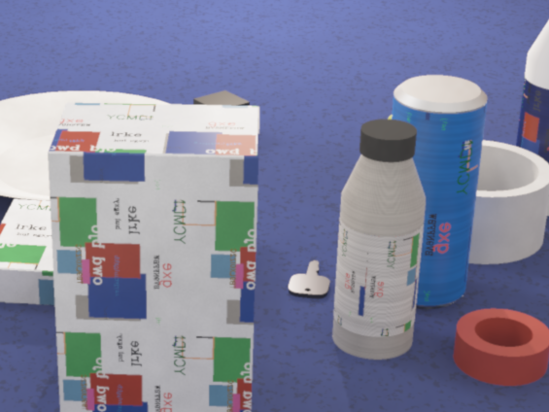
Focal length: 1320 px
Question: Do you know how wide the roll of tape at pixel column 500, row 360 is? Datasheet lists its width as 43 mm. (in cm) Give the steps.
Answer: Physical size = 4.3 cm (given)
Answer: 4.3 cm
